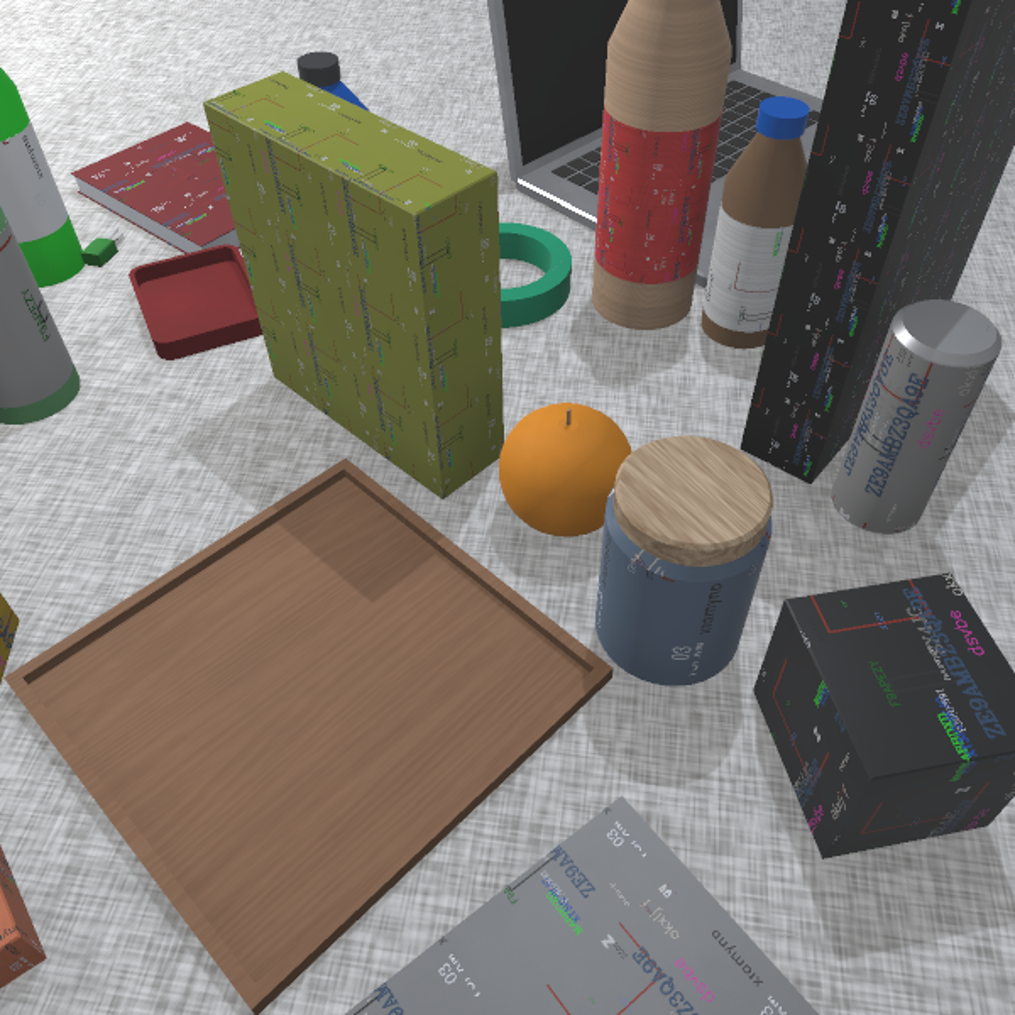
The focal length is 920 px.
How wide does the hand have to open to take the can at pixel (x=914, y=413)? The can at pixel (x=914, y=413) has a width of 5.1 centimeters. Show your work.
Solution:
Physical size = 5.1 cm, as given
No estimate is needed, so the answer is 5.1 cm.
